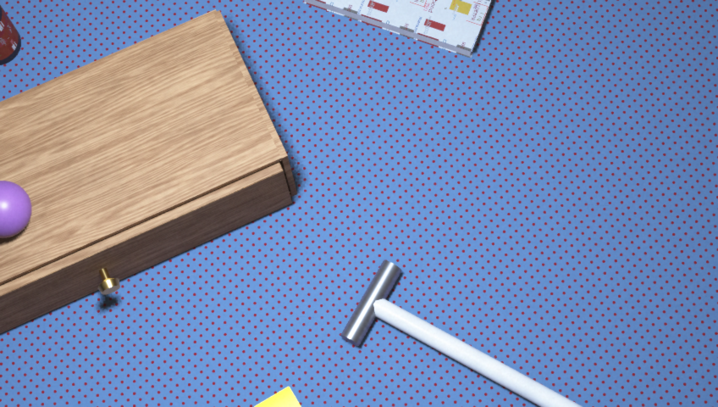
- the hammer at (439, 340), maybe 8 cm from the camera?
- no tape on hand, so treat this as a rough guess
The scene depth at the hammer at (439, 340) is 171 cm.
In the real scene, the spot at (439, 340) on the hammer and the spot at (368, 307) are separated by 10 cm, point to point.
